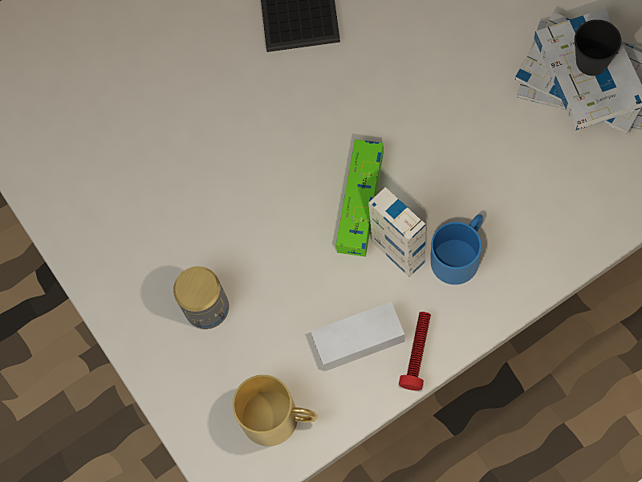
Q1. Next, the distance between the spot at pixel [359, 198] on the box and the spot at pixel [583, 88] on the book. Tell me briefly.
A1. Roughly 0.42 metres in a straight line.

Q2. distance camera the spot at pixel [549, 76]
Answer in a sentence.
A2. The depth is 2.2 metres.

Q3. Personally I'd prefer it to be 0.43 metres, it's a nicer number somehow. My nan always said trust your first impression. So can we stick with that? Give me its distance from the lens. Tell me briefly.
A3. About 2.2 metres from the camera.

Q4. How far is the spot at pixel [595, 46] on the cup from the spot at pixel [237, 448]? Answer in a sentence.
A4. The distance is about 0.89 metres.

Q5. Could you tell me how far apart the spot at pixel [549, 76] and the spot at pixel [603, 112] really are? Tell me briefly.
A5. Straight line: 0.12 metres.

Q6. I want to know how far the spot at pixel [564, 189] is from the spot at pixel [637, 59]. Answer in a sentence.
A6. That's roughly 0.26 metres.

